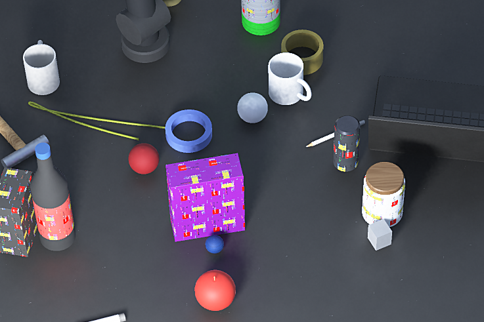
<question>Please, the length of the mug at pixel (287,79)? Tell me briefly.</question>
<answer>Around 0.11 metres long.</answer>
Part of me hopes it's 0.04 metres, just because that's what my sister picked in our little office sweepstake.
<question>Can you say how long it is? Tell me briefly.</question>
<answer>I'd put the mug at pixel (287,79) at 0.11 metres.</answer>
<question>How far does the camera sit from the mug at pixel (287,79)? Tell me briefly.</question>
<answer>The camera is 3.85 metres from the mug at pixel (287,79).</answer>
